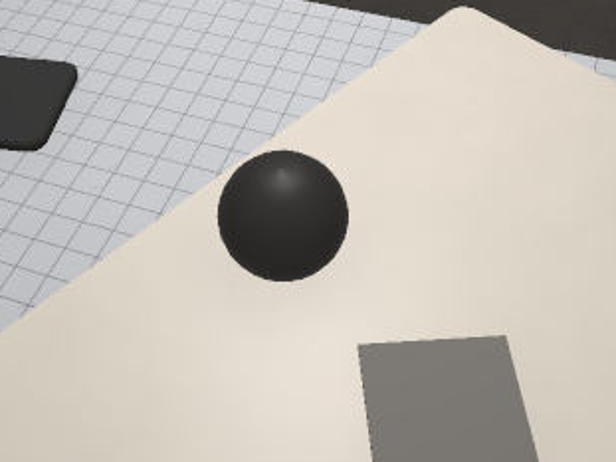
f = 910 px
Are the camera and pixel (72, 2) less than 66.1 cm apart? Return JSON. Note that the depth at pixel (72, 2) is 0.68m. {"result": false}
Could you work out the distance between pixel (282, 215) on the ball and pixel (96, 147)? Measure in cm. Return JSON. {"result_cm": 17.9}
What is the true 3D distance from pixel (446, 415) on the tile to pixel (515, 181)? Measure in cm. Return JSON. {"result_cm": 16.7}
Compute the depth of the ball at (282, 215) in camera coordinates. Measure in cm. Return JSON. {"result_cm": 46.3}
